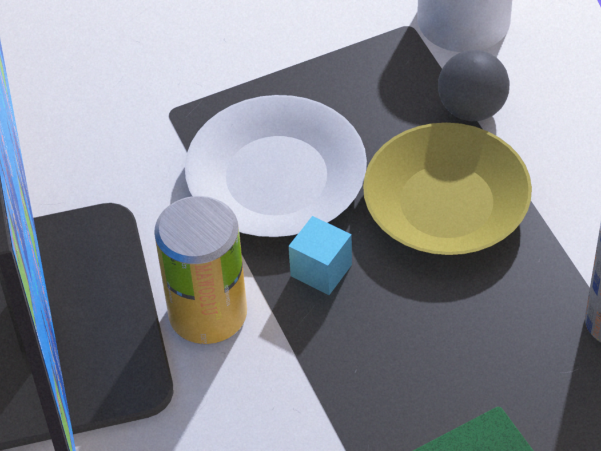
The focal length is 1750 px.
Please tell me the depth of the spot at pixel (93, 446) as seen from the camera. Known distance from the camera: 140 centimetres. 140 centimetres
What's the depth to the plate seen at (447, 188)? approximately 153.9 centimetres
